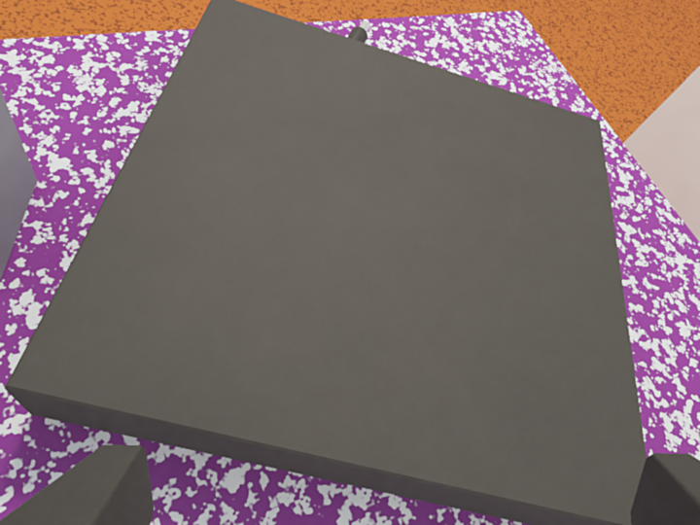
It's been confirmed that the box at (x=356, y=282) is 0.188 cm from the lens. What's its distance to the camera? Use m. 0.188 cm can't be right. It looks like about 0.188 m.
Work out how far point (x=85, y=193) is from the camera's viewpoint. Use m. 0.212 m
